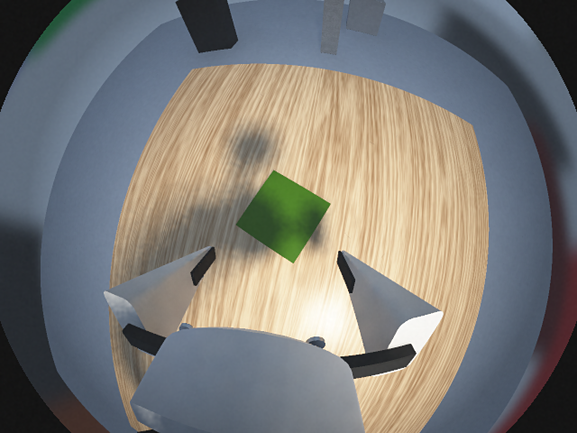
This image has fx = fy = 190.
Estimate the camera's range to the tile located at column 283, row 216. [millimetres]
197 mm
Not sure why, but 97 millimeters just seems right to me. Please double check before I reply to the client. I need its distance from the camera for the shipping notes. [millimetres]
197 mm
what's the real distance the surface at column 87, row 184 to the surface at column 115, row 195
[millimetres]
825 mm
